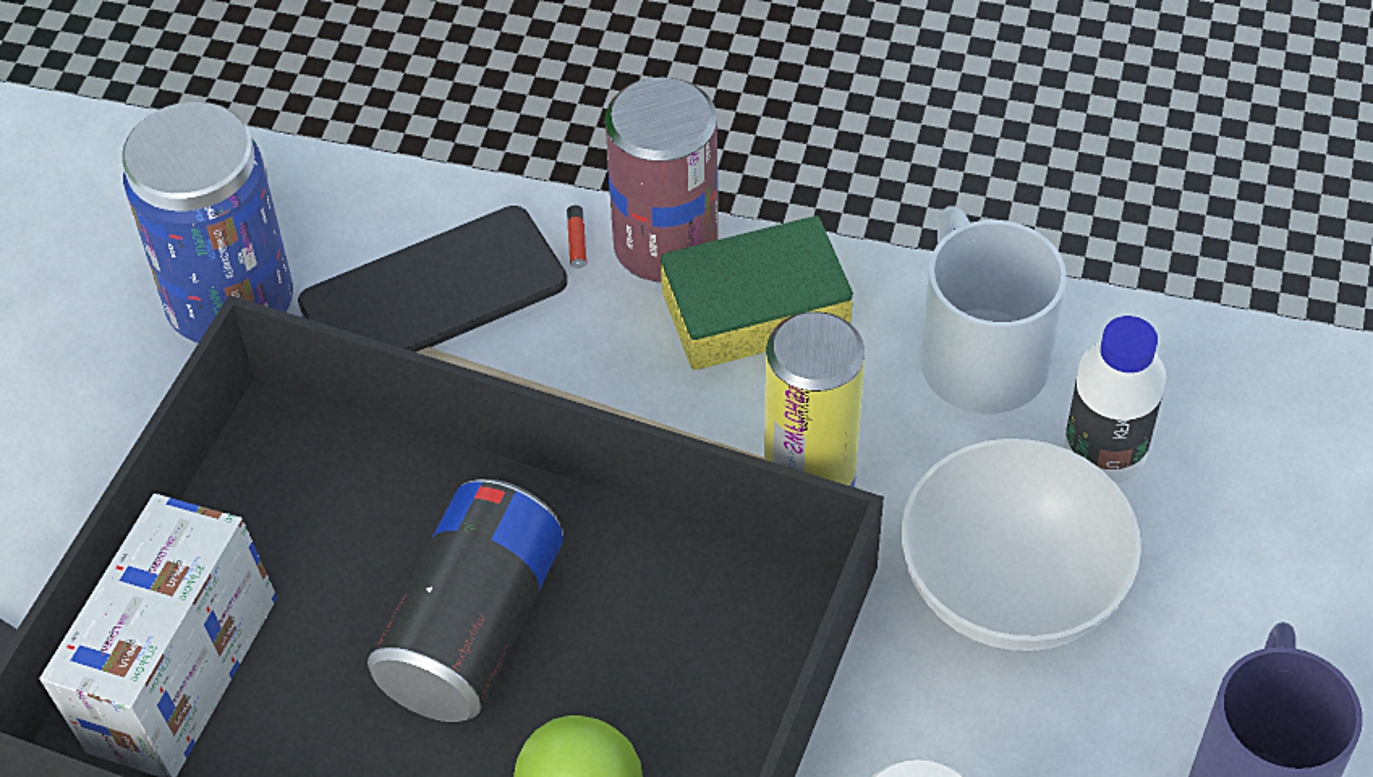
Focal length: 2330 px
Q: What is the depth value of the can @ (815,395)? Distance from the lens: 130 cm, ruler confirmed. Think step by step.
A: Distance from the camera = 130.0 cm (as stated)
No estimate is needed, so the answer is 130.0 cm.
